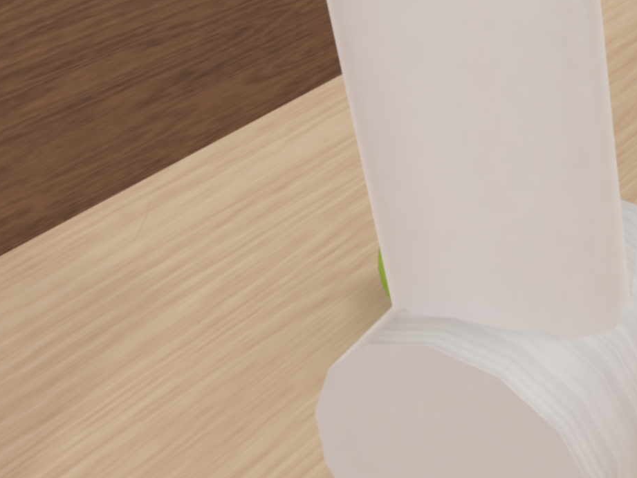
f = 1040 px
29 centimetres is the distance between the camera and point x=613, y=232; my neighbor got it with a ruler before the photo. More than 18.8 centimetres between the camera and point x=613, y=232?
yes
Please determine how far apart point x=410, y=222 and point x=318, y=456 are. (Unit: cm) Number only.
22.4
